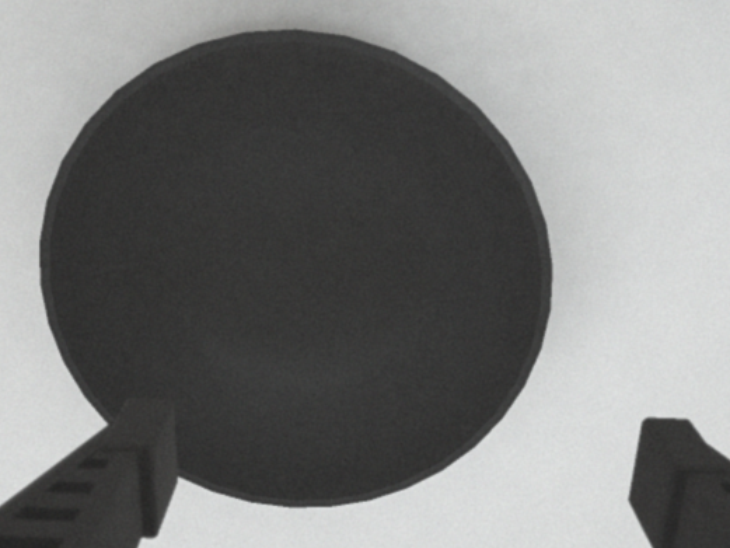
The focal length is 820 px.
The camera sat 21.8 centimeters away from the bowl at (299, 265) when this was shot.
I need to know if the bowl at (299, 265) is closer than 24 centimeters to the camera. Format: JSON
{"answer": true}
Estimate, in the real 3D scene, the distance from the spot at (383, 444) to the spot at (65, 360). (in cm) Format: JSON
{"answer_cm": 8.6}
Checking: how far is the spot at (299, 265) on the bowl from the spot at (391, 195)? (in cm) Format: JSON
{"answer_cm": 3.1}
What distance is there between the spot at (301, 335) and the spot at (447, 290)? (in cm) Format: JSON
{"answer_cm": 4.2}
